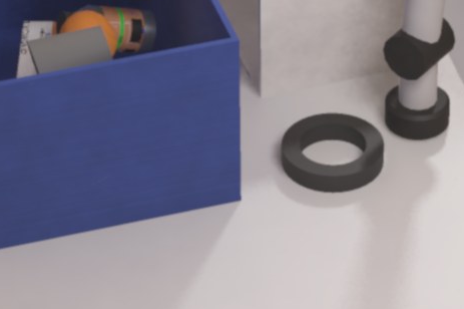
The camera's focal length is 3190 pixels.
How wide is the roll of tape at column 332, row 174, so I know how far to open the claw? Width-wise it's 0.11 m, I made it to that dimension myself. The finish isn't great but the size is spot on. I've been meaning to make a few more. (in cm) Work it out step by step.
True span ≈ 11.0 cm (from the question)
So the width is 11.0 cm.
